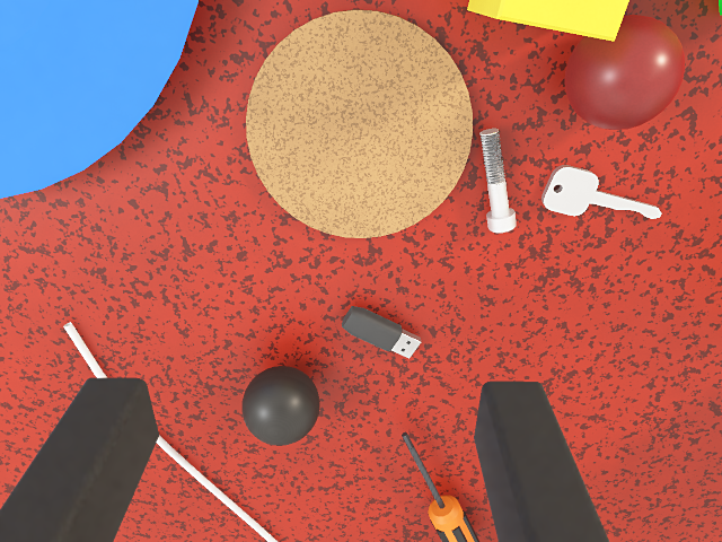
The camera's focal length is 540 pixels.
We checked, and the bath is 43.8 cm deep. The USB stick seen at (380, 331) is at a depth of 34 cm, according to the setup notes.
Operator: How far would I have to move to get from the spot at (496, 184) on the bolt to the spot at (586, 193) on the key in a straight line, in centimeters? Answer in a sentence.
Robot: The spot at (496, 184) on the bolt and the spot at (586, 193) on the key are 5.4 cm apart.
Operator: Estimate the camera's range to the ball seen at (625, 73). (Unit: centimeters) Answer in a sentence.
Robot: The range from the camera to the ball seen at (625, 73) is 23.1 cm.
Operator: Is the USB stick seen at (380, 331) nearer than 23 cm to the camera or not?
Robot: No.
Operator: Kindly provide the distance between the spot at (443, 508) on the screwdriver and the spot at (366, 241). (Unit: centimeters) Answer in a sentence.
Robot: Taking depth into account, the spot at (443, 508) on the screwdriver and the spot at (366, 241) are 22.8 cm apart.
